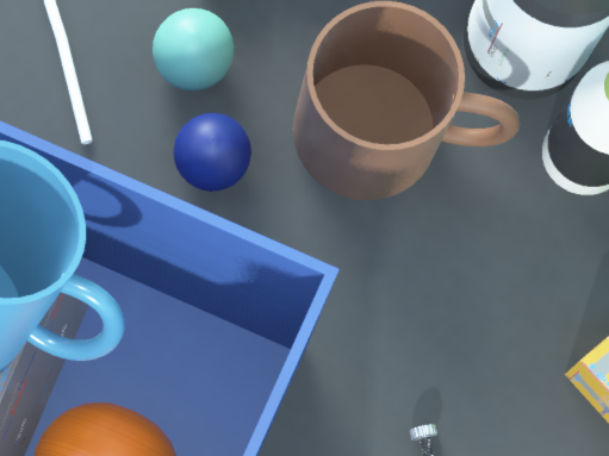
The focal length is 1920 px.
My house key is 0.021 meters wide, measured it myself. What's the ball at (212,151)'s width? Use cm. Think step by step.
Distance from the camera ≈ 104.5 cm
Opposite edges: (174, 152), (250, 152)
Span in pixels = 250 - 174 = 76 px
Physical span = distance from the camera · span in pixels / focal length = 104.5 · 76 / 1920 = 4.1 cm
